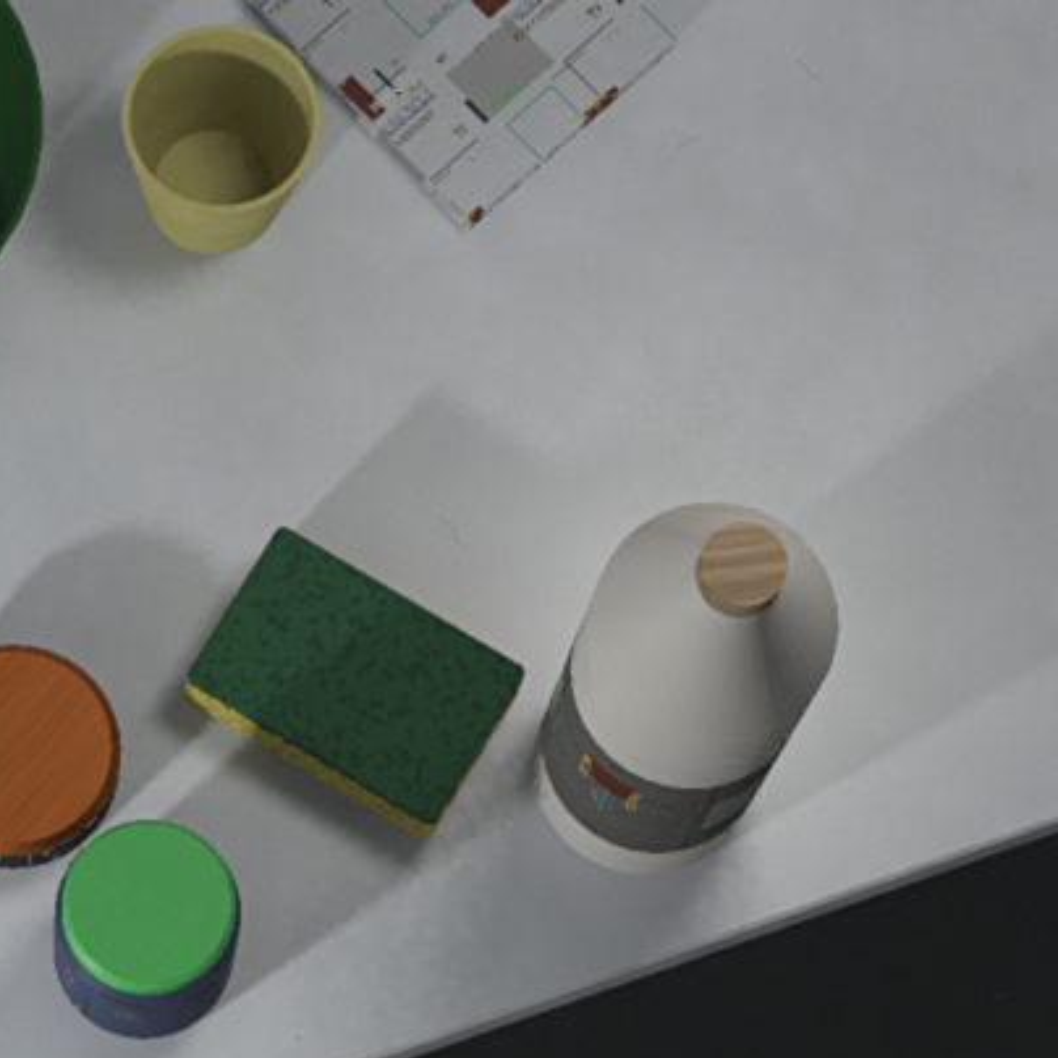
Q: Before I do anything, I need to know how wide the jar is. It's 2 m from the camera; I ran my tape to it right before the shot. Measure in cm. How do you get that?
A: Distance = 200.0 cm (from the question)
Edge pixels: (56, 929), (239, 929)
Span in pixels = 239 − 56 = 183 px
Focal length ≈ 5440 px
Real span = distance × span in pixels / focal length = 200.0 × 183 / 5440 = 6.7 cm
